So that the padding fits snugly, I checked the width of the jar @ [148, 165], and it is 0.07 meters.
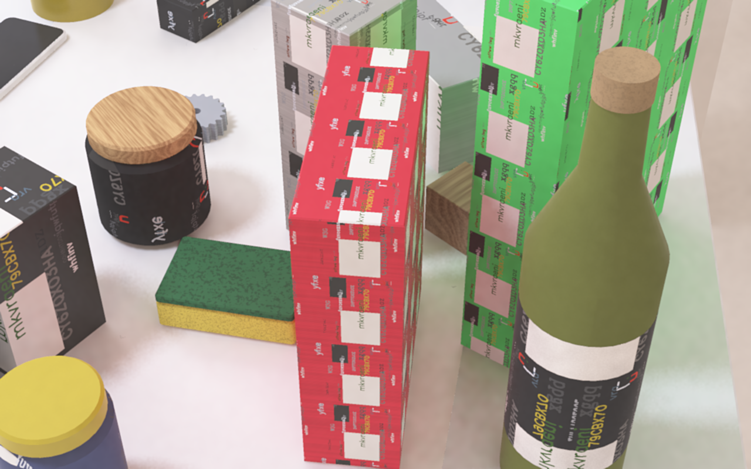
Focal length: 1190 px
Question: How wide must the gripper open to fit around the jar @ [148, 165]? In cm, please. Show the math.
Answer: Actual size = 7.0 cm (given)
No estimate is needed, so the answer is 7.0 cm.
